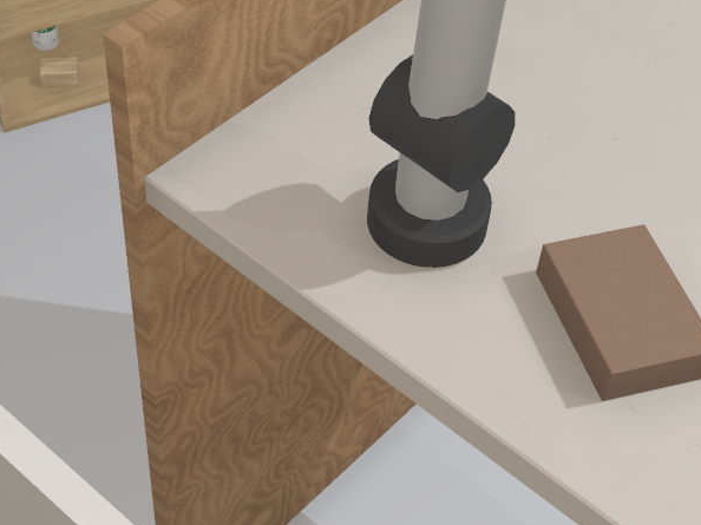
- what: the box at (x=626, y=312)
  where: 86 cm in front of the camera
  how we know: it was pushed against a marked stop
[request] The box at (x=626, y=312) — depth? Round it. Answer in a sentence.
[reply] That's 86 cm.
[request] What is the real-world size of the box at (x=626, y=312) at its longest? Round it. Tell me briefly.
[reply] 12 cm.
